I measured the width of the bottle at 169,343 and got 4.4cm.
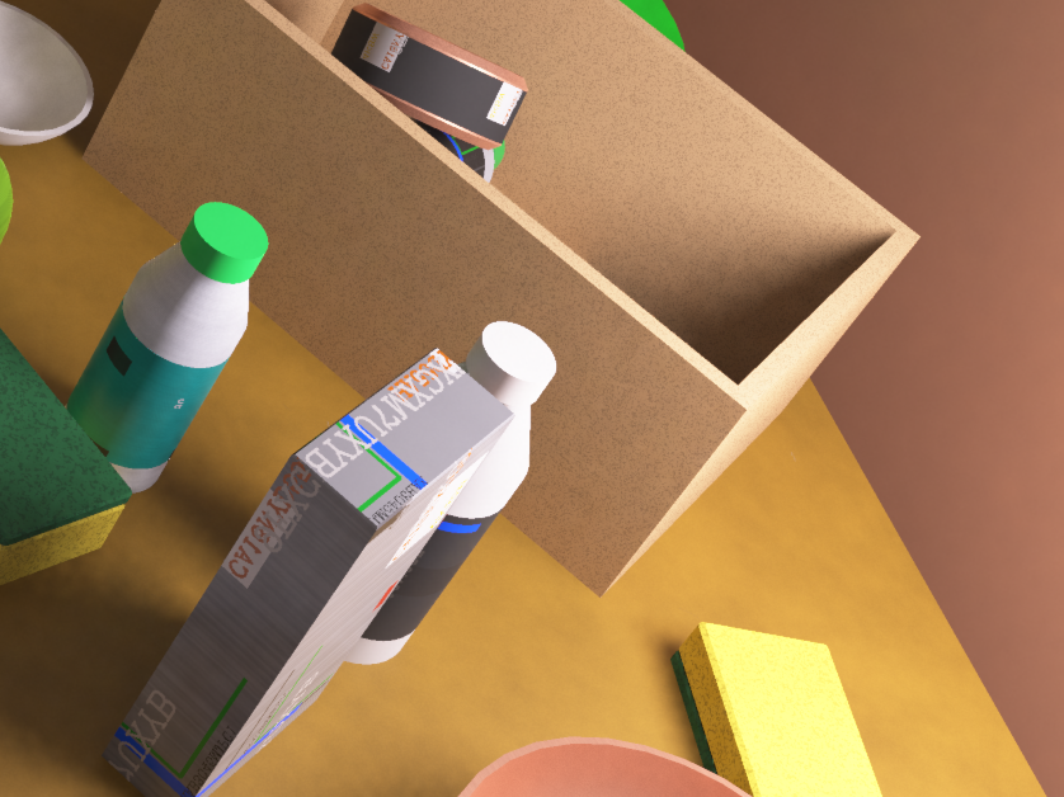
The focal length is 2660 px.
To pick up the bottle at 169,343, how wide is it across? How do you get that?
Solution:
Physical size = 4.4 cm (given)
Answer: 4.4 cm
